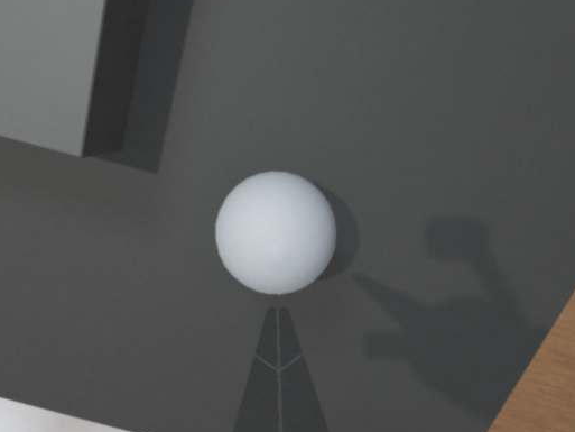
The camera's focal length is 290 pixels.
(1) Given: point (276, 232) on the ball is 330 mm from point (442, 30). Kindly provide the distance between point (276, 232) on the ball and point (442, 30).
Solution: 330 mm.
